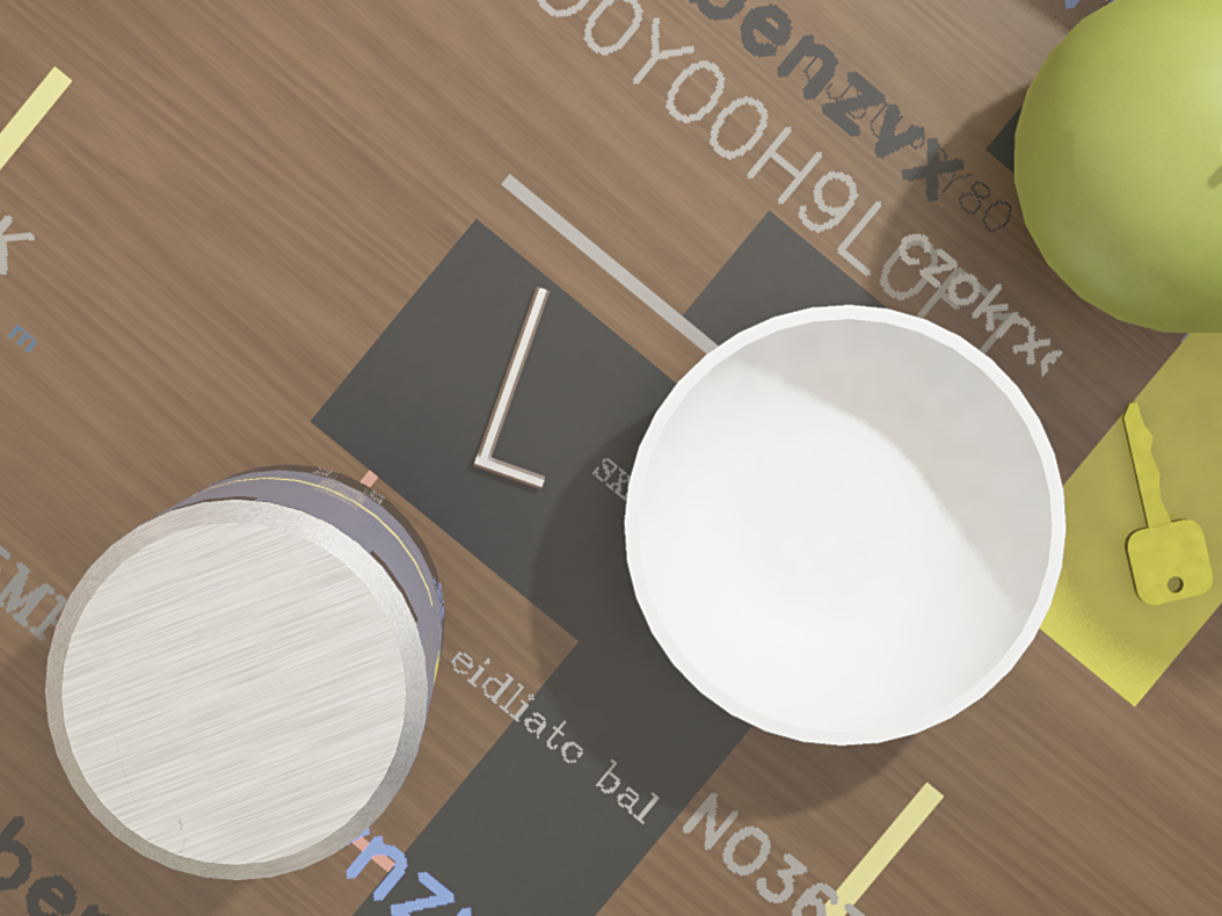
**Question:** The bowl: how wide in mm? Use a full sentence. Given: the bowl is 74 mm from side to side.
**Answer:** The bowl measures 74 mm across.

